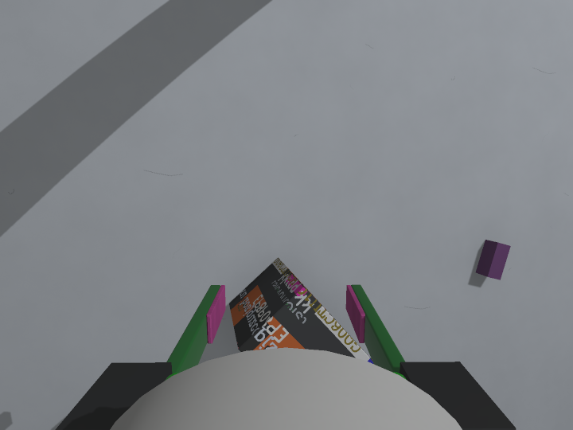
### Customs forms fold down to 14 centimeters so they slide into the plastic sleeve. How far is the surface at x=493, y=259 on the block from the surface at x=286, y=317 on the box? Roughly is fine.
28 centimeters

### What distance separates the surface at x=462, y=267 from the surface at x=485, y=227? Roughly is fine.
6 centimeters

